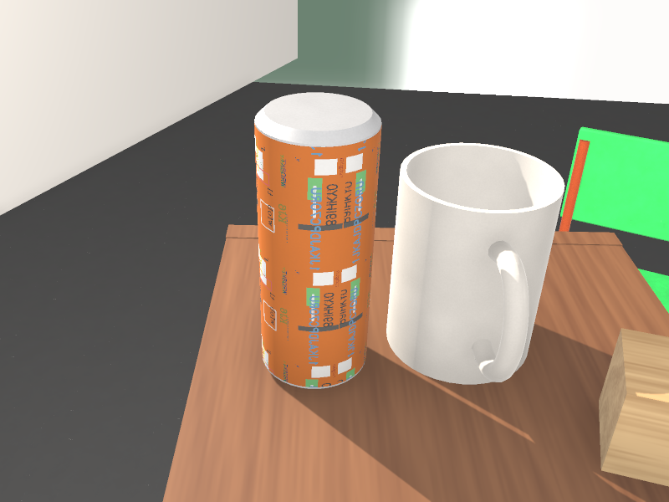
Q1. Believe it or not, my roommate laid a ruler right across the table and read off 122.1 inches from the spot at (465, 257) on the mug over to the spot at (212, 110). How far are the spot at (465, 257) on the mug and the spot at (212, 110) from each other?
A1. 122.1 inches

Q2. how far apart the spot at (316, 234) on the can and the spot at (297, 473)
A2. approx. 3 inches

